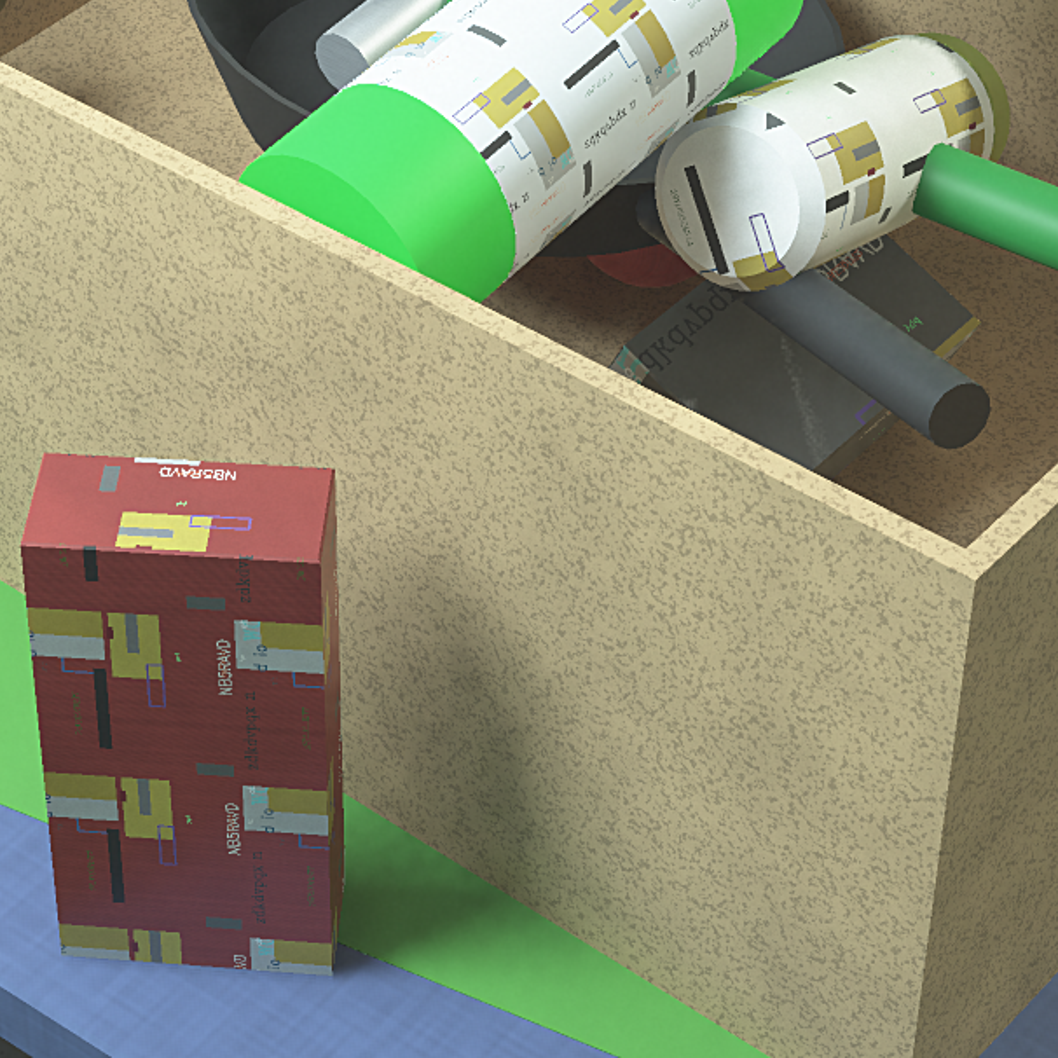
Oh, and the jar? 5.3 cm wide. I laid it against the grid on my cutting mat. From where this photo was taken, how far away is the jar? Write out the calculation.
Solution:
Real size ≈ 5.3 cm (from the question)
Edge pixels: (794, 73), (872, 239)
Size in pixels = √((872 - 794)² + (239 - 73)²) = 183 px
Focal length ≈ 3530 px
Depth = focal length × real size / size in pixels = 3530 × 5.3 / 183 = 102.2 cm
